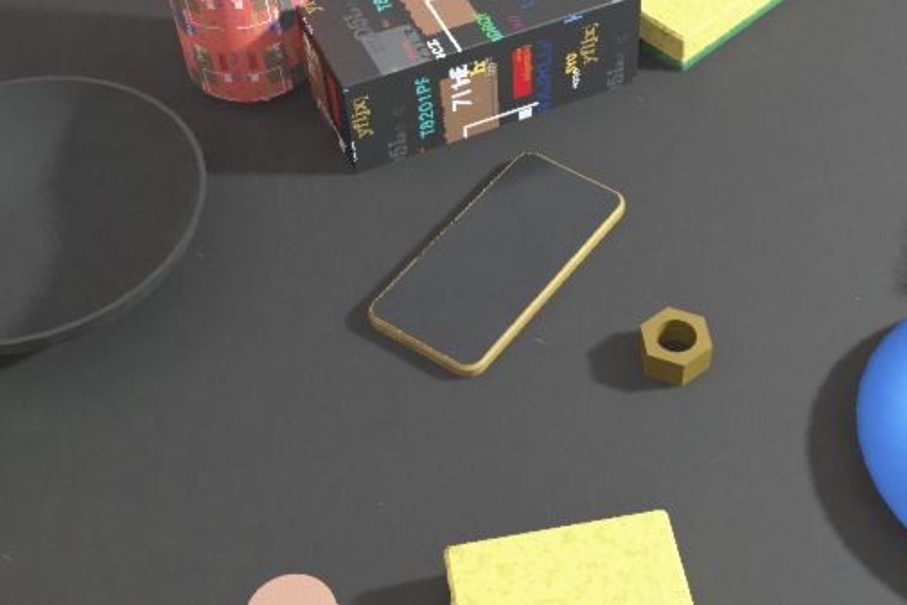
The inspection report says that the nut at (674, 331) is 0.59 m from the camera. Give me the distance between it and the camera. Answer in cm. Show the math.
Distance: about 59.0 cm (given)
Answer: 59.0 cm
